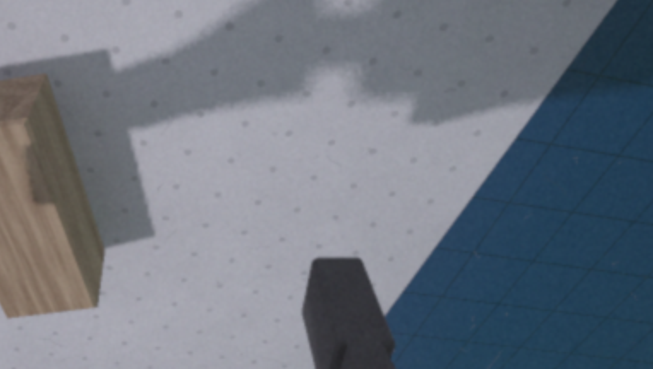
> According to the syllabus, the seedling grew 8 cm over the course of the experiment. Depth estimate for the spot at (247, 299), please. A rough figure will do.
The z-distance from the camera to the spot at (247, 299) is 20 cm.
